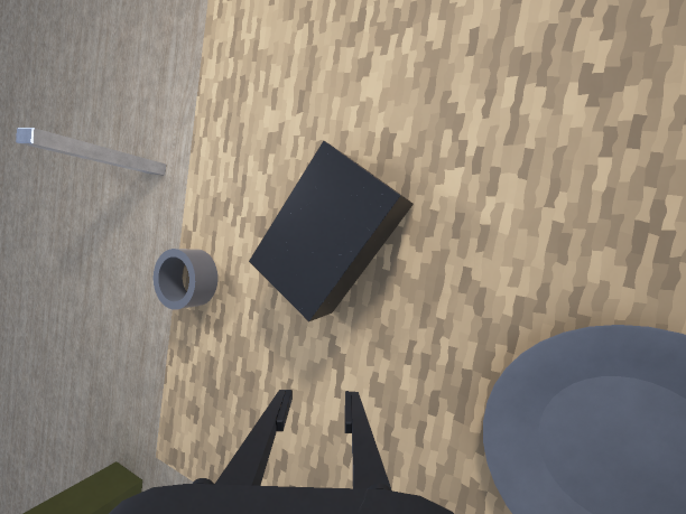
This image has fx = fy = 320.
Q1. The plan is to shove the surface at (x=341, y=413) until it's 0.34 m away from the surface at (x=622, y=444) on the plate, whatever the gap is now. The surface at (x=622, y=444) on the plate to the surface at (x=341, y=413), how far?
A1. 0.321 m.

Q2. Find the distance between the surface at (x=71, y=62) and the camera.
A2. 1.94 m.

